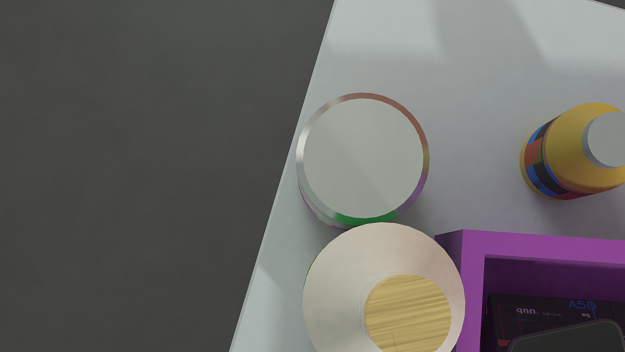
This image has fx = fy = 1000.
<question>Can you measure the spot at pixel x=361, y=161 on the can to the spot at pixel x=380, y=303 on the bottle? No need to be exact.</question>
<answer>8 inches</answer>
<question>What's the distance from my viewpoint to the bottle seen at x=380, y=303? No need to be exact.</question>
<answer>14 inches</answer>
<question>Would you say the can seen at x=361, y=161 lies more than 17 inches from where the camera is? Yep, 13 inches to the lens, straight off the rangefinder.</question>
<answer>No</answer>
